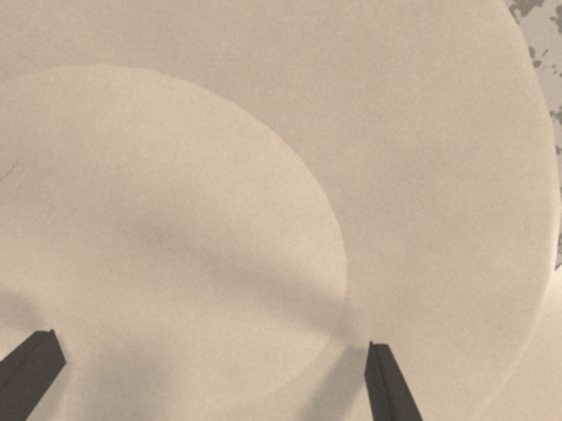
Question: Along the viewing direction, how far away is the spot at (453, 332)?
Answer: 0.106 meters.

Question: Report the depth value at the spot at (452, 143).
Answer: 0.08 meters.

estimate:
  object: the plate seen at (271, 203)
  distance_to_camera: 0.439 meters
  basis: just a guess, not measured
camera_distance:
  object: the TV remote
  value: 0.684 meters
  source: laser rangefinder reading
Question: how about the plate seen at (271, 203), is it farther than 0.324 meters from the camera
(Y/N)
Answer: N.

